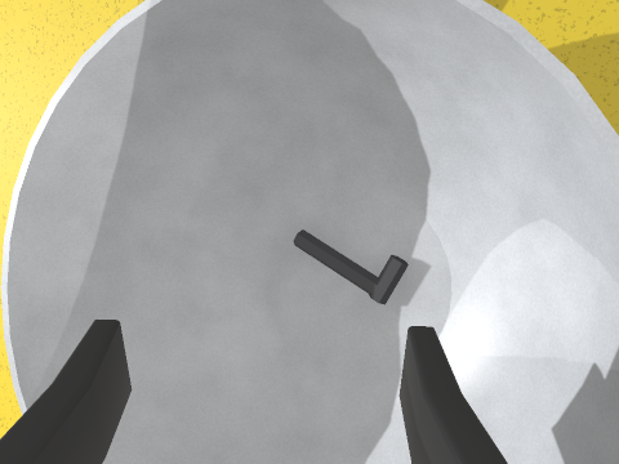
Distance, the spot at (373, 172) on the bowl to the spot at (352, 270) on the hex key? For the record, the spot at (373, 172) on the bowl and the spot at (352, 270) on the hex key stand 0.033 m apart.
0.033 m
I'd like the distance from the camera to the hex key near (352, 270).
0.19 m
